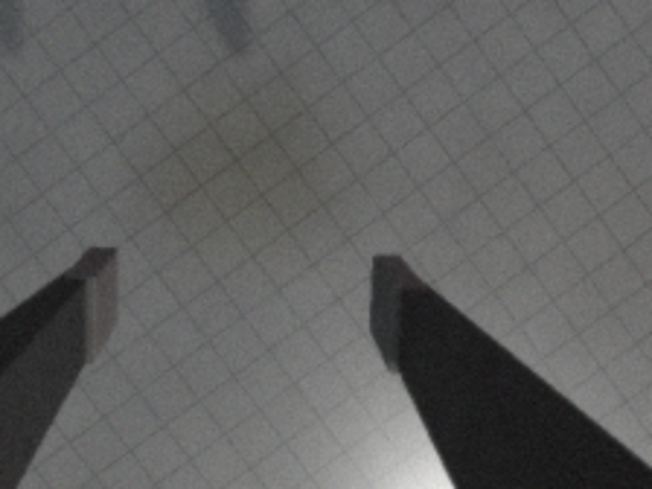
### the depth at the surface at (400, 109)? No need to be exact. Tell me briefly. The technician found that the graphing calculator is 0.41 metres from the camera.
It's roughly 0.18 metres from the lens.

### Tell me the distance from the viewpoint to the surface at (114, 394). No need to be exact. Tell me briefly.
Close to 0.19 metres.

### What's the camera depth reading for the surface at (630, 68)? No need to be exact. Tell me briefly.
The surface at (630, 68) sits about 0.19 metres away.

